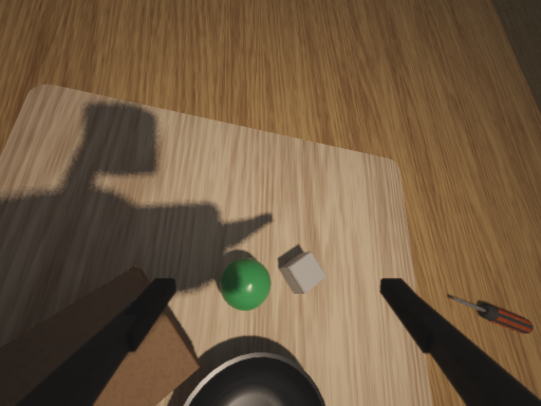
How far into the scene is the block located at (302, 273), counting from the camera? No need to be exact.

About 0.23 m.

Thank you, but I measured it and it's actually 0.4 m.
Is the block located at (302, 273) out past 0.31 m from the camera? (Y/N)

Y.

